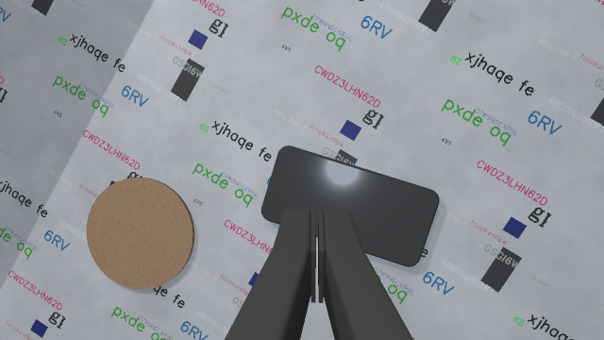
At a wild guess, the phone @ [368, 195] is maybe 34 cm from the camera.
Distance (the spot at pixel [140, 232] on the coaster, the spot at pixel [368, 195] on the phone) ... 21.1 cm
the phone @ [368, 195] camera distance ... 30.5 cm
